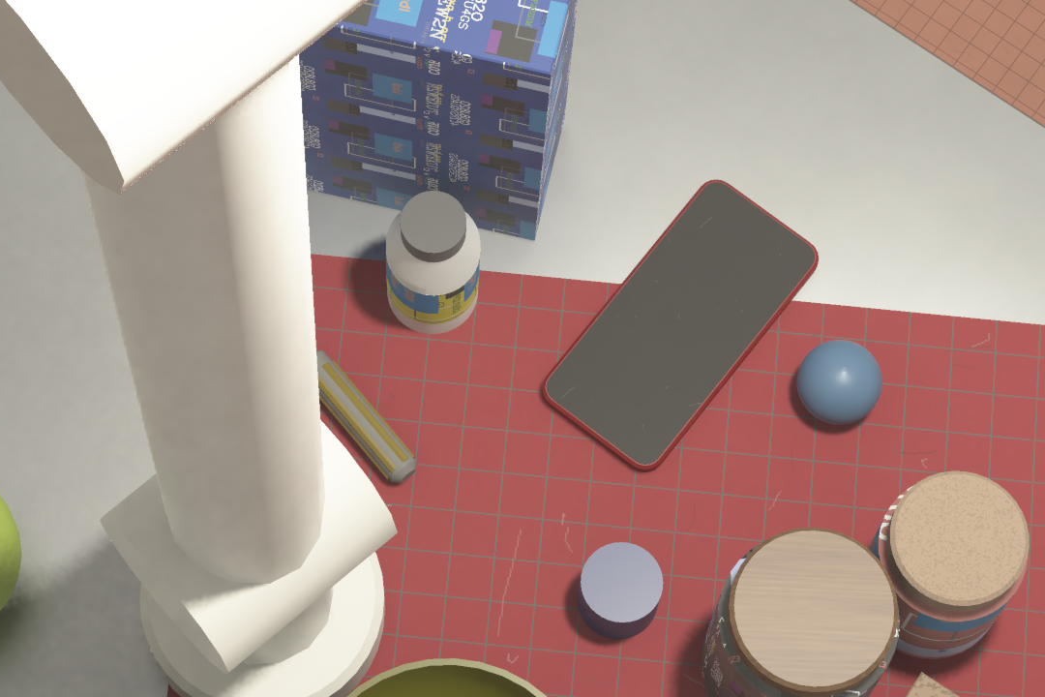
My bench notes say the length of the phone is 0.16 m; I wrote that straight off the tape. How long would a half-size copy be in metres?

0.08 meters

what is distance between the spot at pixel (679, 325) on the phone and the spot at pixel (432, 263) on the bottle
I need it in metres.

0.16 meters

